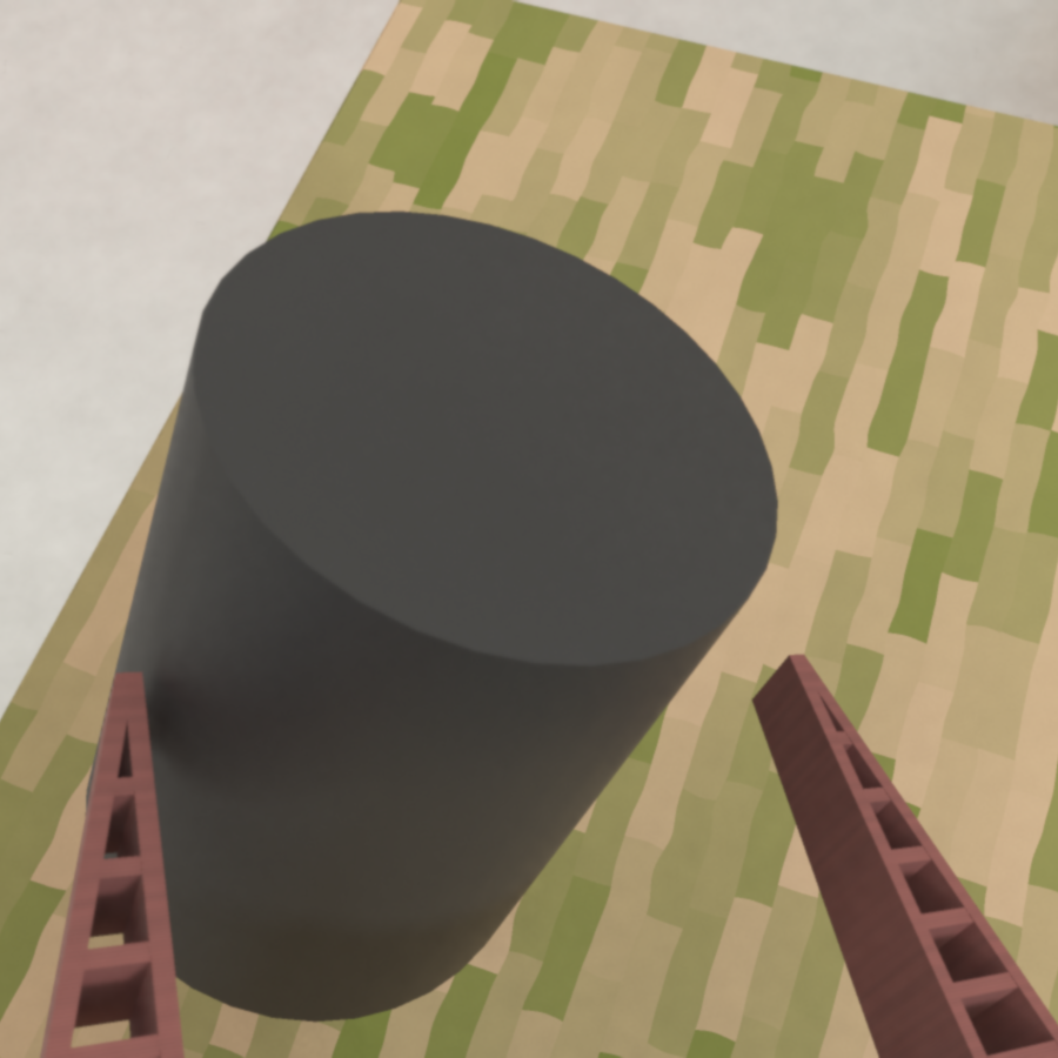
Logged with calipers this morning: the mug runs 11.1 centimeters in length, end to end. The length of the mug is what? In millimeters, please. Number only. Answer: 111
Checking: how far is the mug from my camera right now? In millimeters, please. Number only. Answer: 128
